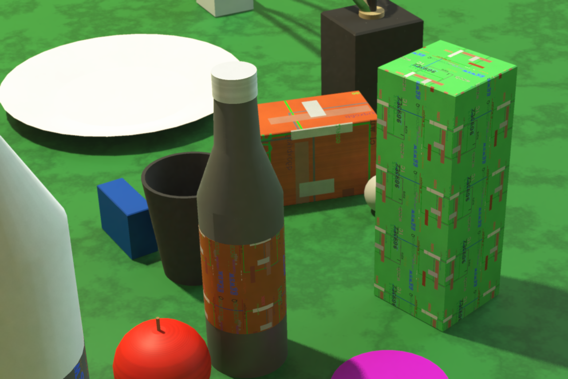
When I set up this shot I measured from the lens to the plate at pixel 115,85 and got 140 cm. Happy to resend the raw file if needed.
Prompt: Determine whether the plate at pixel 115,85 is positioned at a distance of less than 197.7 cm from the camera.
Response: yes

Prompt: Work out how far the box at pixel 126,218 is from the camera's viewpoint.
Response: approx. 104.9 cm

